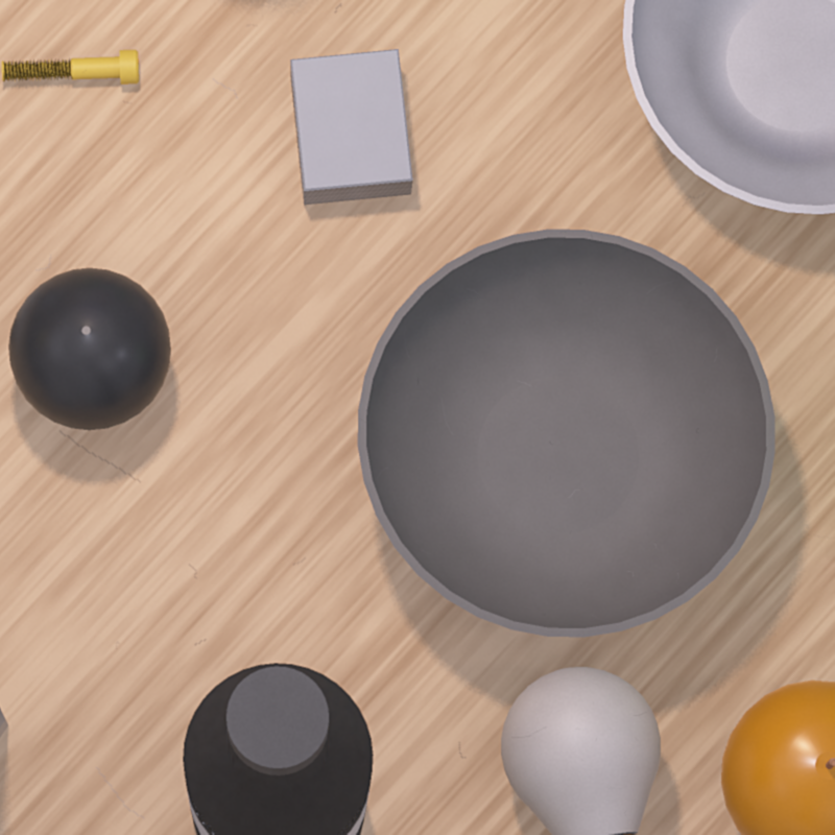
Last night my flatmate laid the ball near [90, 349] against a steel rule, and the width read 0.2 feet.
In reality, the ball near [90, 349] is 0.2 feet wide.
